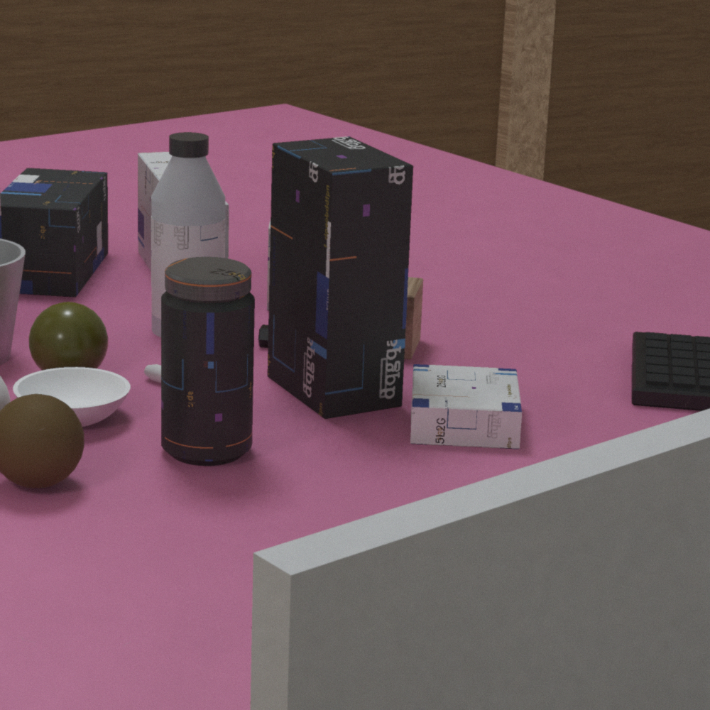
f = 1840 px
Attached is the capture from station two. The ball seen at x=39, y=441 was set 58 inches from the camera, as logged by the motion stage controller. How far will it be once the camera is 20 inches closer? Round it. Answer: 38 inches
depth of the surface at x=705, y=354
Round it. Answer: 72 inches
